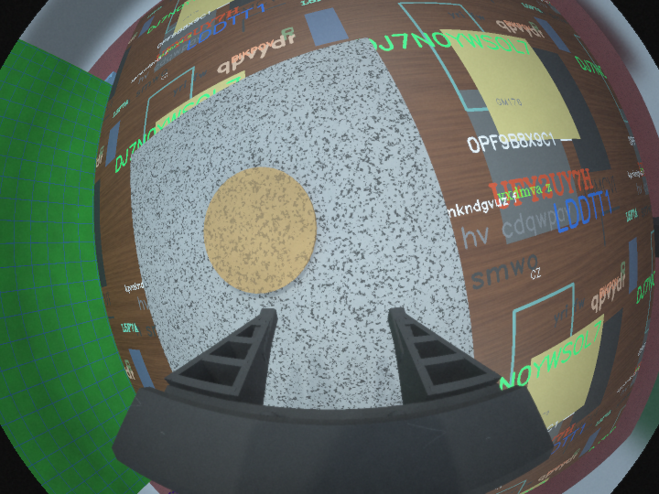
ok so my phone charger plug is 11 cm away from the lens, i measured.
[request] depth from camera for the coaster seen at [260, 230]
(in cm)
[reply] Along the camera's viewing axis, the coaster seen at [260, 230] is 15.4 cm out.
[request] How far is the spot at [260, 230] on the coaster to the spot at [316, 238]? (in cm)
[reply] Straight-line distance, the spot at [260, 230] on the coaster to the spot at [316, 238]: 3.9 cm.
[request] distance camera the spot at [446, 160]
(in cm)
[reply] Seen from the camera, the spot at [446, 160] lies at a depth of 13.9 cm.
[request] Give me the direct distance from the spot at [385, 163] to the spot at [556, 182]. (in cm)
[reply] Measured in 3D, the distance from the spot at [385, 163] to the spot at [556, 182] is 15.3 cm.
